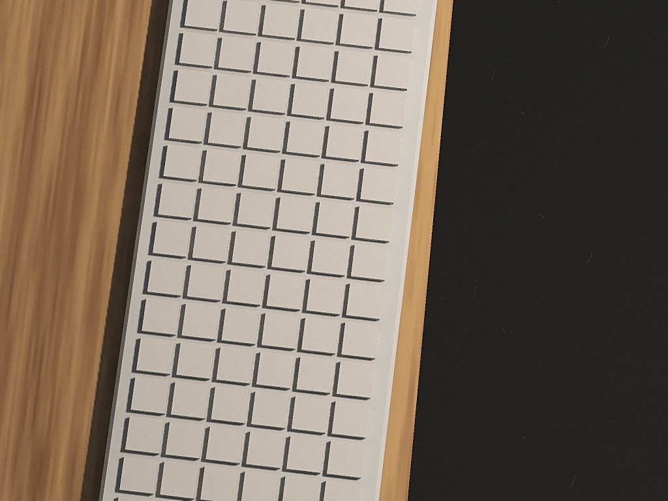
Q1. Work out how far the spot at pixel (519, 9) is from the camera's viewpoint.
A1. about 2.12 meters

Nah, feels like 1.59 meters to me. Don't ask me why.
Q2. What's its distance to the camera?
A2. about 2.12 meters

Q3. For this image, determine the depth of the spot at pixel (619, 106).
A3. about 2.1 meters

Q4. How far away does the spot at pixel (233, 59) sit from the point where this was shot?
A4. about 1.23 meters

